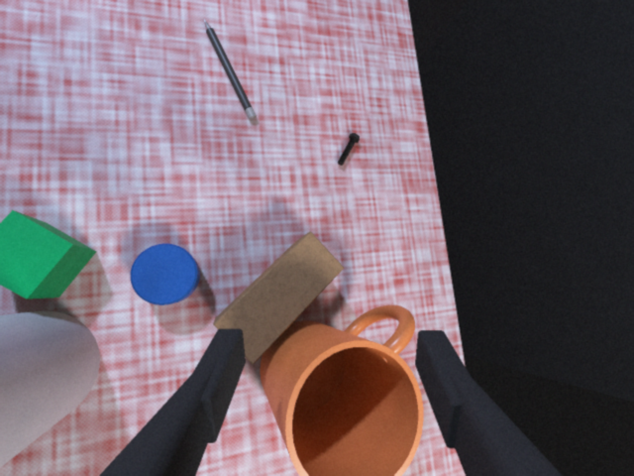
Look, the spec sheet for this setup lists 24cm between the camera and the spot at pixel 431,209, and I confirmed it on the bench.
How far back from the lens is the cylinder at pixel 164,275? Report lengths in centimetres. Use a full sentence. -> The range from the camera to the cylinder at pixel 164,275 is 16.2 cm.
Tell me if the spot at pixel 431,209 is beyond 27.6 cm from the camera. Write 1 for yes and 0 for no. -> 0
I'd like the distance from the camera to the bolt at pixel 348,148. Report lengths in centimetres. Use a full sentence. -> The camera depth at the bolt at pixel 348,148 is 22.2 cm.
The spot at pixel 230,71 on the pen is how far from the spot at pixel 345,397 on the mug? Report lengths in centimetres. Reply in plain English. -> Straight-line distance, the spot at pixel 345,397 on the mug to the spot at pixel 230,71 on the pen: 21.6 cm.
